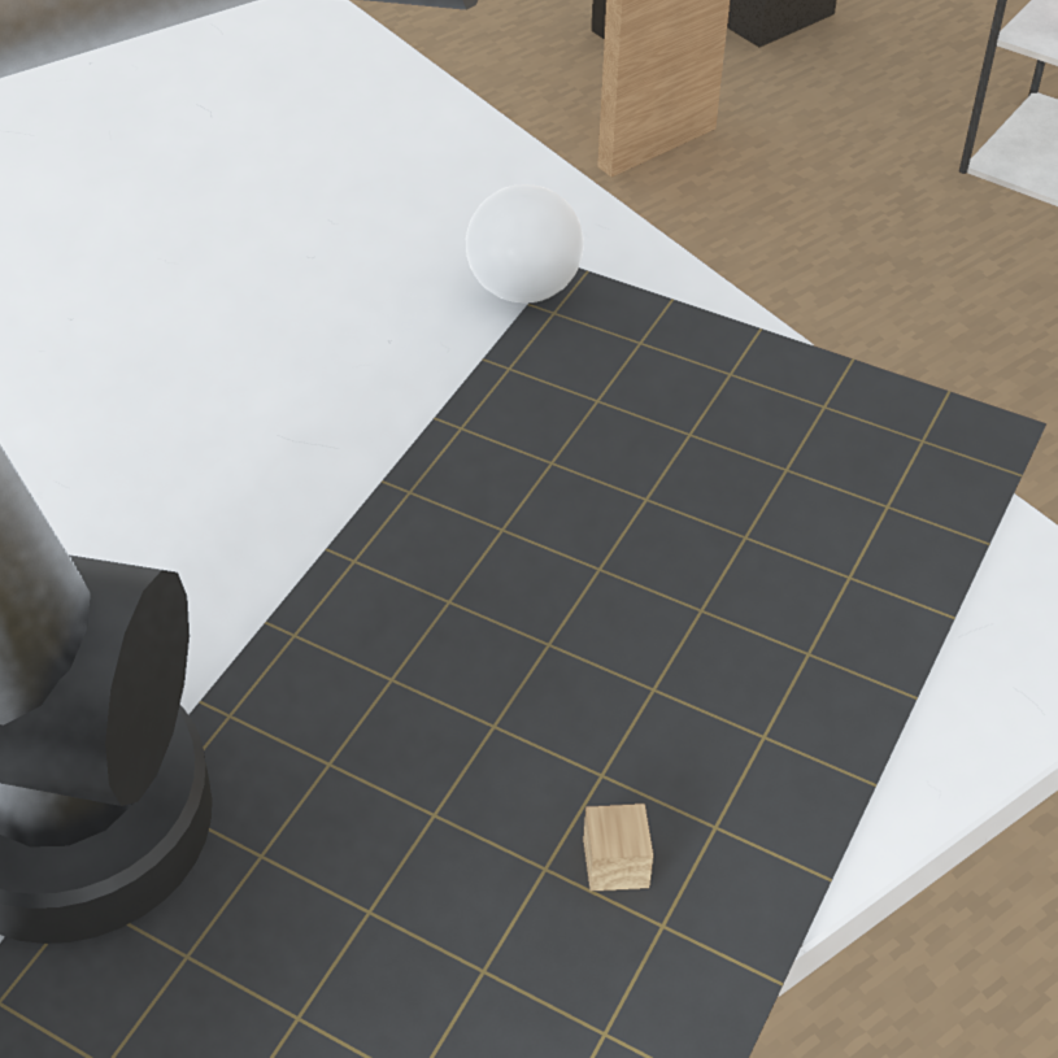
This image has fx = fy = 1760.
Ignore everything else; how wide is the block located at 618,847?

2.7 cm

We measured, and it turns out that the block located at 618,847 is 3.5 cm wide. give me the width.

3.5 cm

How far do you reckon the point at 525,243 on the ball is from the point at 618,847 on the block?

48 cm

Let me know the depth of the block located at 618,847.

94.9 cm

